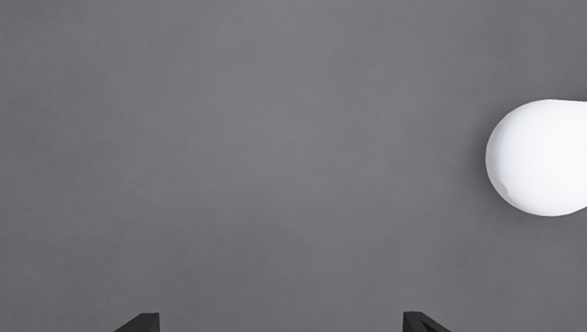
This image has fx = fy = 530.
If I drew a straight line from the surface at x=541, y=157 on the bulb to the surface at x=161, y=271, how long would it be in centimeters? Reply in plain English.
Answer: Going straight from the surface at x=541, y=157 on the bulb to the surface at x=161, y=271 covers 18.8 centimetres.
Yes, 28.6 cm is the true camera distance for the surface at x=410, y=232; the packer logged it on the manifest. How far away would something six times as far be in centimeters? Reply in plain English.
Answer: Going by the figure you gave, it's 171.6 centimetres.
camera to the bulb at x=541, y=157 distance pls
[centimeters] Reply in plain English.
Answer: The bulb at x=541, y=157 is at a depth of 24.2 centimetres.
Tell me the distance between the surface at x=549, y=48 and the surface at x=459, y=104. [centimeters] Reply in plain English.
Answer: Taking depth into account, the surface at x=549, y=48 and the surface at x=459, y=104 are 6.3 centimetres apart.
